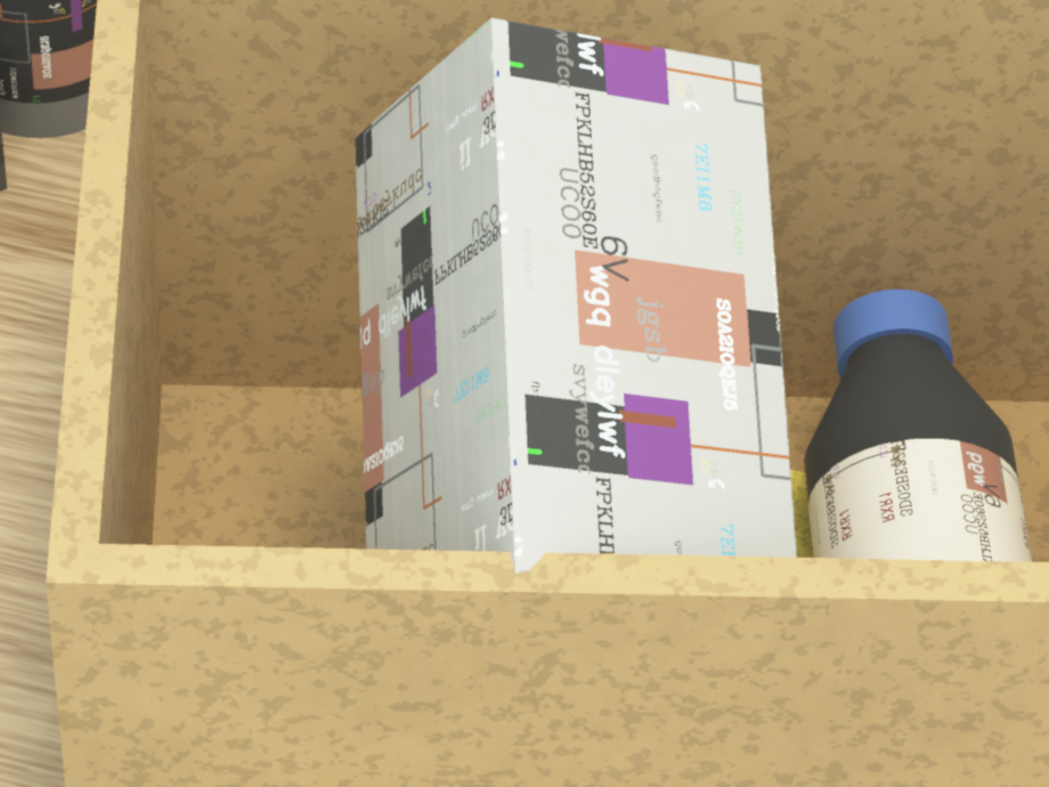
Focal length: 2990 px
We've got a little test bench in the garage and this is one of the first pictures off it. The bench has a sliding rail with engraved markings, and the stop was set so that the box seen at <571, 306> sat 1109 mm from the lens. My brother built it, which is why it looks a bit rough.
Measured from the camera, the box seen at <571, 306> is 1109 mm away.
